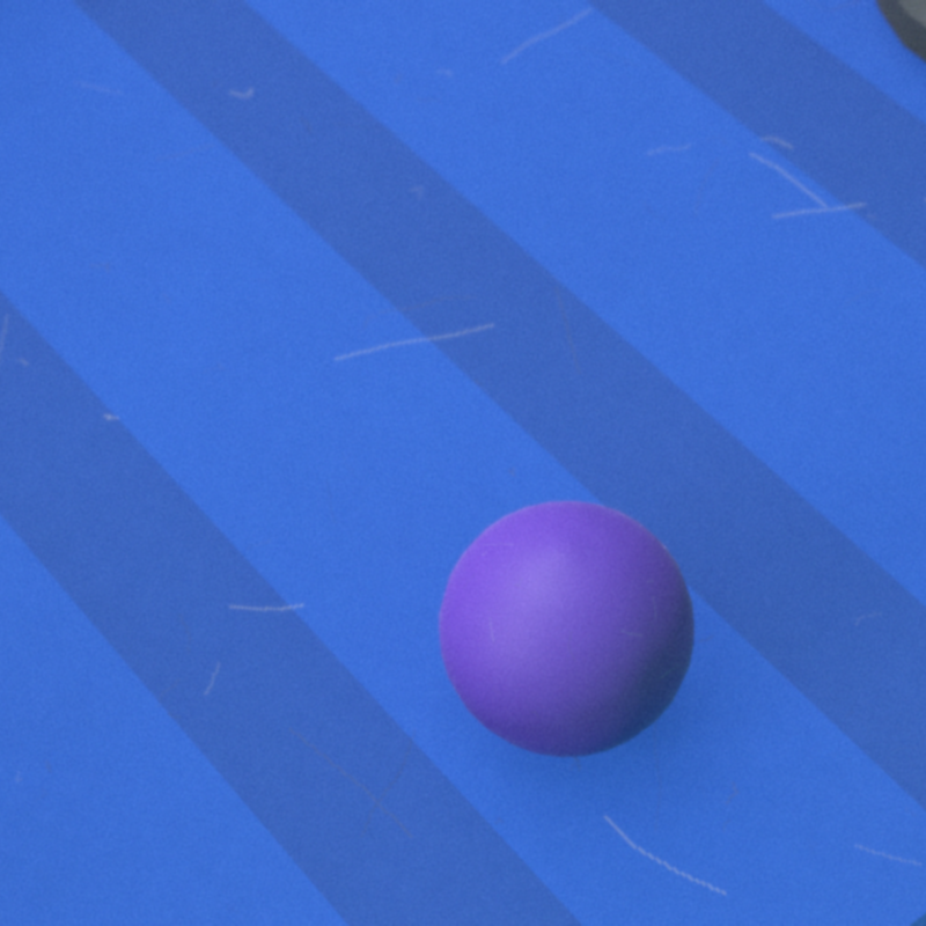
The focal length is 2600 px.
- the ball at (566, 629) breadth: 0.03 m
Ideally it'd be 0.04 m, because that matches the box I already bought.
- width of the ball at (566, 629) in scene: 0.03 m
